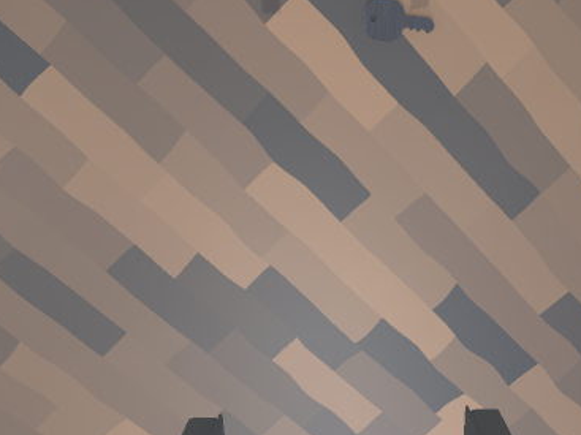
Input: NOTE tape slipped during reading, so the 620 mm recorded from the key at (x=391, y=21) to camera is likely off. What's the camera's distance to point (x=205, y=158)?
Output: 334 mm
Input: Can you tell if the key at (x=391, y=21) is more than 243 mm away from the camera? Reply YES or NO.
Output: YES
